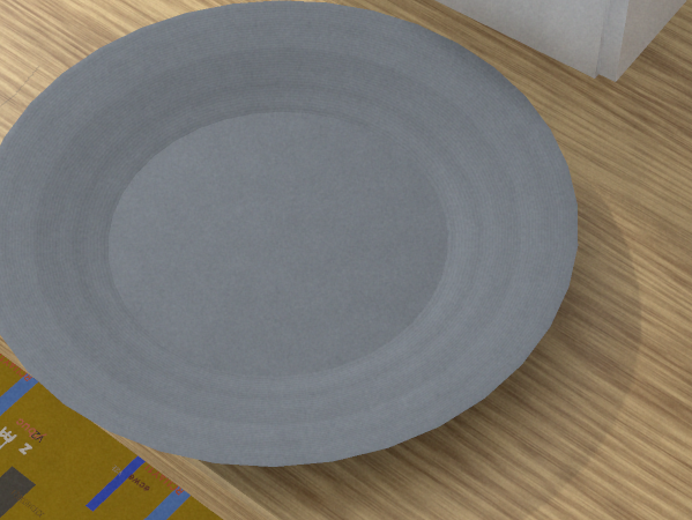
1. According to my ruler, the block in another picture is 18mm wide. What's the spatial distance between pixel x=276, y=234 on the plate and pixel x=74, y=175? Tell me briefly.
approx 89mm
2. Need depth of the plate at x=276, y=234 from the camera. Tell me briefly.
Roughly 736mm.
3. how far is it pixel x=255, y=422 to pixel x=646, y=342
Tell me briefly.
Roughly 160mm.
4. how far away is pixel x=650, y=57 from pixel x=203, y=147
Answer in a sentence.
They're about 207mm apart.
